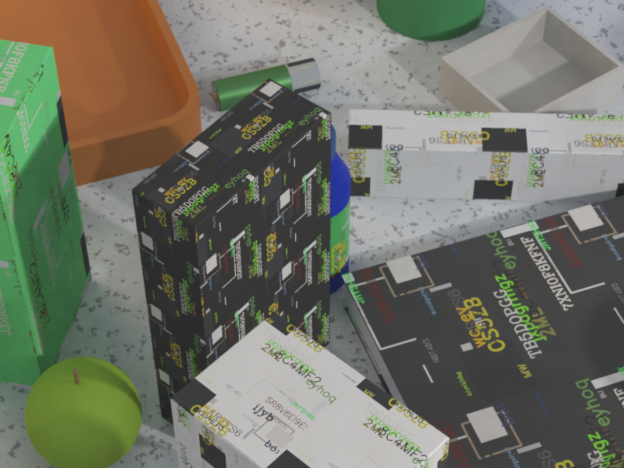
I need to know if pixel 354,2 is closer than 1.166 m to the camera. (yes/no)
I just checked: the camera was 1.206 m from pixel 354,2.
no
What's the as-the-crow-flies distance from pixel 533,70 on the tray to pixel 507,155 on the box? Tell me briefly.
Between pixel 533,70 on the tray and pixel 507,155 on the box, the distance is 0.141 m.
